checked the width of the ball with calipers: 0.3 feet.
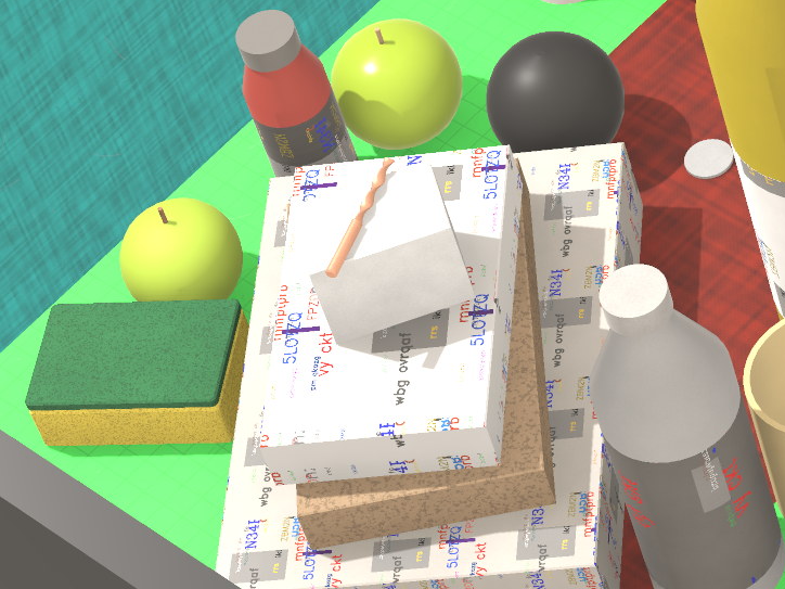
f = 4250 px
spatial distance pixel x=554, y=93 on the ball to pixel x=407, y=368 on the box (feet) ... 0.9
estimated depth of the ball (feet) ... 9.2
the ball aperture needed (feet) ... 0.3
